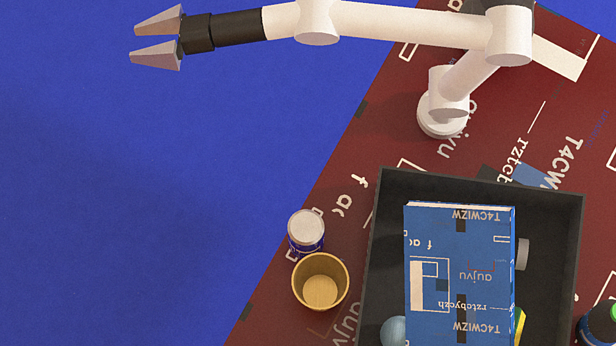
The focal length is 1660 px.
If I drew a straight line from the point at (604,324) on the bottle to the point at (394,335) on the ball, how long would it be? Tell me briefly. About 0.31 m apart.
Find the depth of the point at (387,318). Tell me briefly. 2.47 m.
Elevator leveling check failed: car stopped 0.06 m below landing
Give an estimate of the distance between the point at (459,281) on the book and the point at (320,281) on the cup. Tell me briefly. That's roughly 0.26 m.
